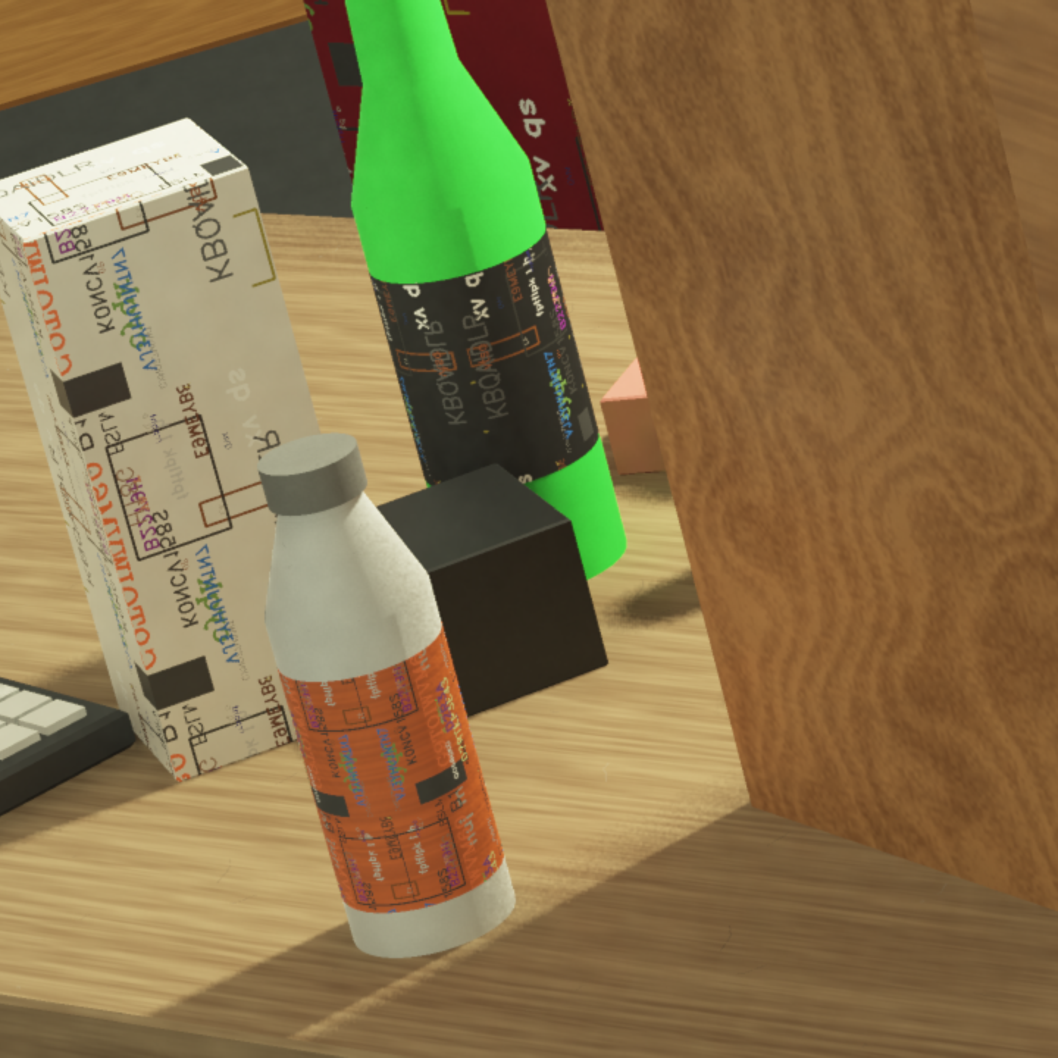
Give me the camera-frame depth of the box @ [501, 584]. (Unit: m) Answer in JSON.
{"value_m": 2.29}
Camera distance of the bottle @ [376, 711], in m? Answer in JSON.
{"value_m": 2.1}
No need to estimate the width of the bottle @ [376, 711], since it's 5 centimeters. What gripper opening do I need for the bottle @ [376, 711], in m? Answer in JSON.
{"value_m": 0.05}
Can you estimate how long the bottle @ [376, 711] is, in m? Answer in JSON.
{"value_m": 0.16}
